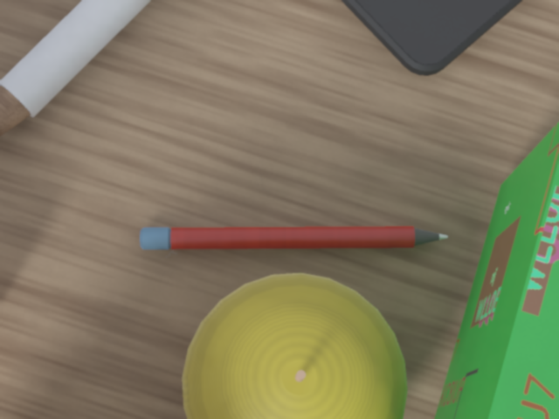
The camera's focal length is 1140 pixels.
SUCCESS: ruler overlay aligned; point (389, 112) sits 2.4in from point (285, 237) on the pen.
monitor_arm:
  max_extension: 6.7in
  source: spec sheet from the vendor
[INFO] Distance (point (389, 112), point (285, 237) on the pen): 2.4in
